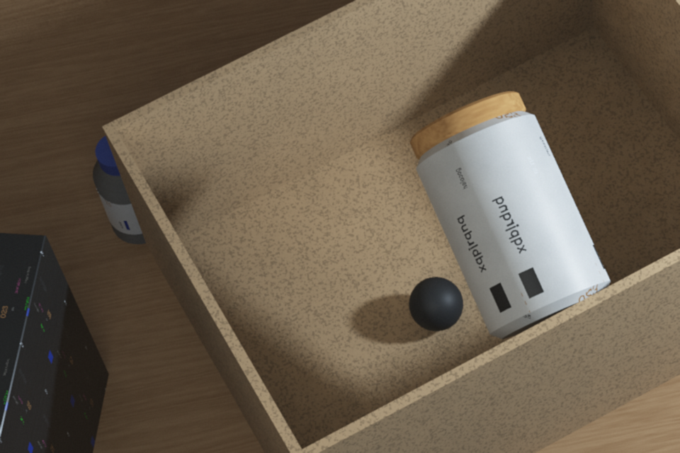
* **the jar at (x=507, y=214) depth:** 141 cm
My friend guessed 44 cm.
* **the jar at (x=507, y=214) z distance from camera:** 141 cm
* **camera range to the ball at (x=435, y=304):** 157 cm
